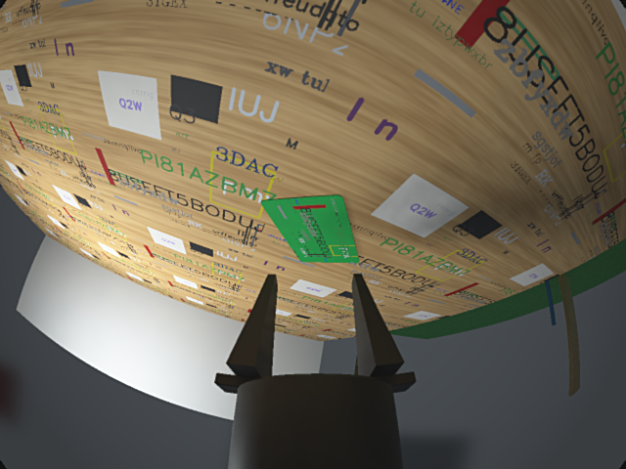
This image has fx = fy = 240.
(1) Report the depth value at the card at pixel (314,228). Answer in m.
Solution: 0.167
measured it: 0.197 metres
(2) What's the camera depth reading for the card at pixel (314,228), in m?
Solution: 0.197
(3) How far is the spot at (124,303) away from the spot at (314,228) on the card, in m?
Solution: 0.859
